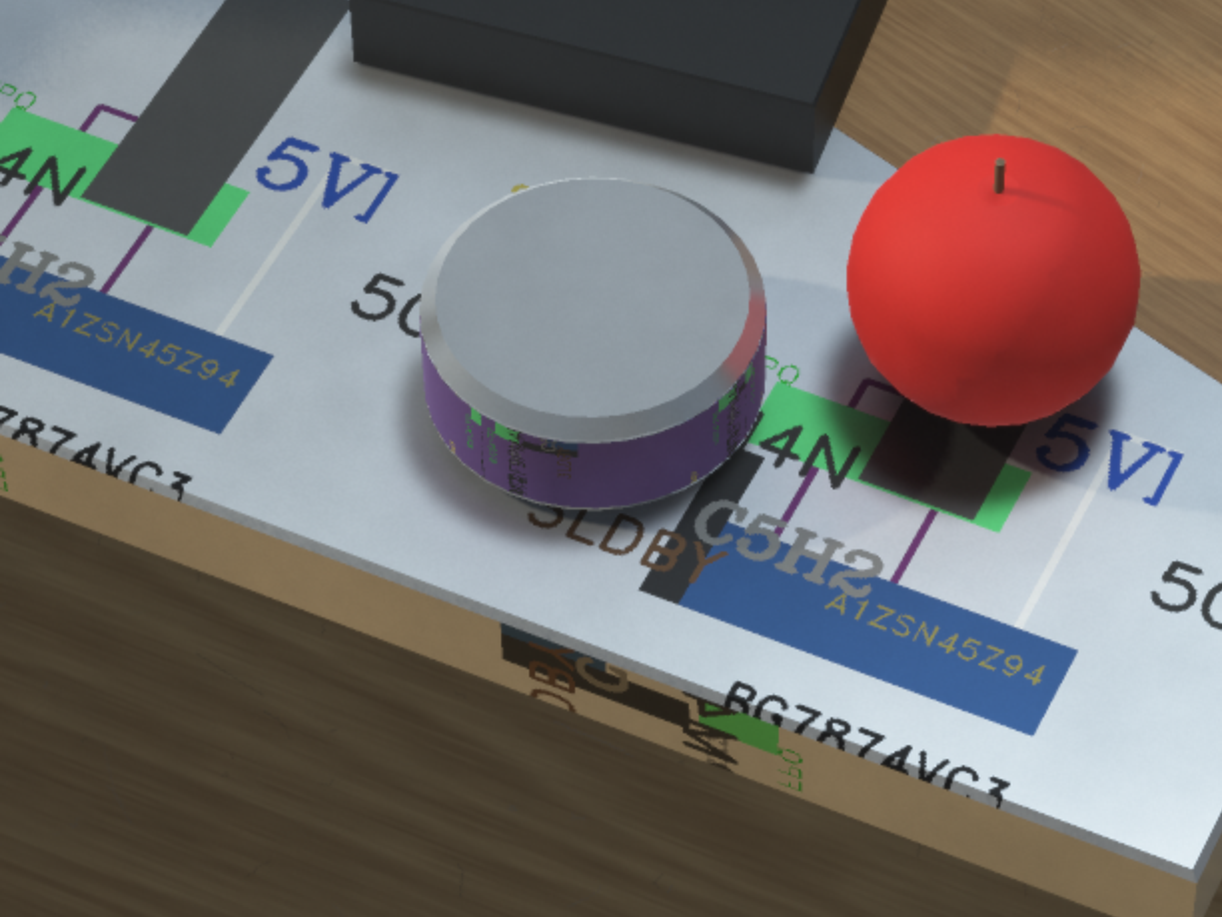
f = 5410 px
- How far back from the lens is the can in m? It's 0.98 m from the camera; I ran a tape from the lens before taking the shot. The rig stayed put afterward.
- 0.98 meters
